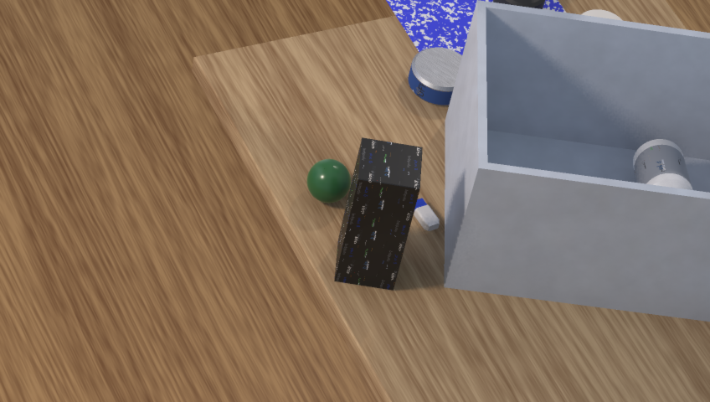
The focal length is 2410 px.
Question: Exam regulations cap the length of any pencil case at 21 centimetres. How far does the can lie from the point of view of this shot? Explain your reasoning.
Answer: True size ≈ 6.2 cm
Edges: (410, 68), (454, 80)
Apparent size = √((454 - 410)² + (80 - 68)²) = 46 px
Depth = focal length × true size / apparent size = 2410 × 6.2 / 46 = 324.8 cm
